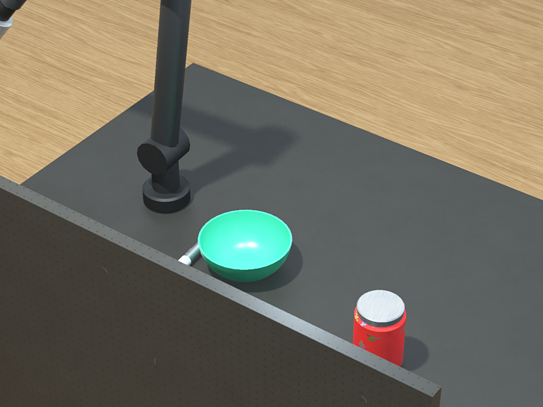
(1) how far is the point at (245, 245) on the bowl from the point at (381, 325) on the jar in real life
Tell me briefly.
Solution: Approximately 42 centimeters.
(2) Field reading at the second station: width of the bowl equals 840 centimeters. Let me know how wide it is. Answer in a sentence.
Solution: About 17 centimeters, going by the photo. Is 840 centimeters a typo?
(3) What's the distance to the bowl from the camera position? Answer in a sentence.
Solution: I'd say 262 centimeters.
